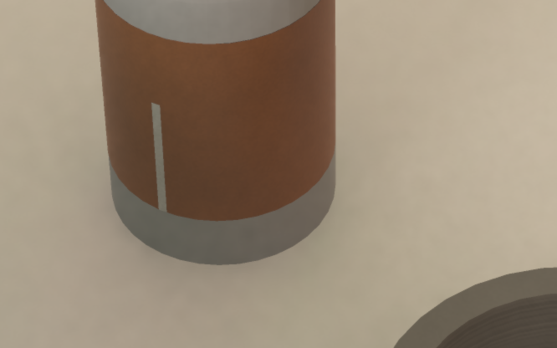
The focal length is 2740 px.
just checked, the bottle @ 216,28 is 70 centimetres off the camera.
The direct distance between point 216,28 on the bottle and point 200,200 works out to 6.3 centimetres.
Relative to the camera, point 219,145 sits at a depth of 72.9 centimetres.
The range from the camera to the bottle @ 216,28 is 70 centimetres.
